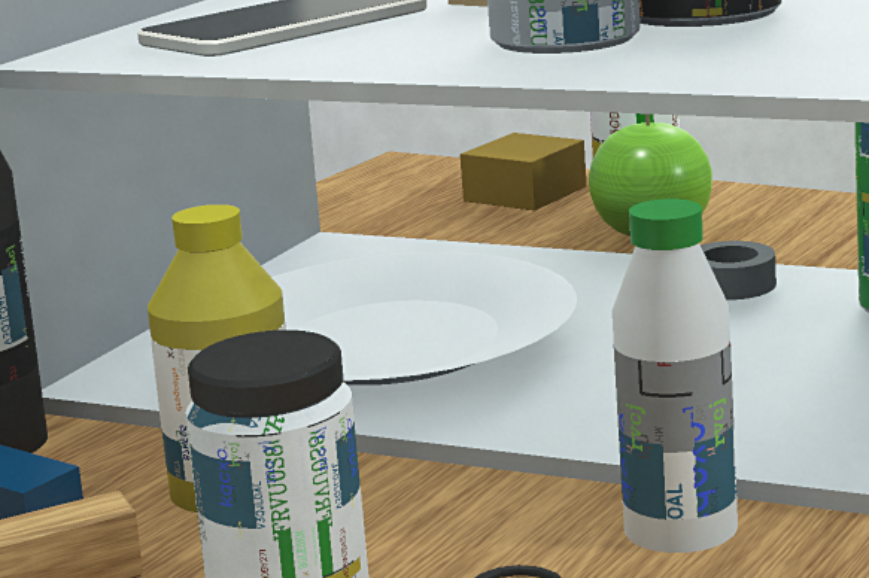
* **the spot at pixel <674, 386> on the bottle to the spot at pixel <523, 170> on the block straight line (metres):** 0.53
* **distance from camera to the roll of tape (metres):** 1.05
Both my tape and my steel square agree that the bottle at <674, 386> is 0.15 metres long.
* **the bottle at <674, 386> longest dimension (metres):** 0.15
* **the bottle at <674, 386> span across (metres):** 0.05
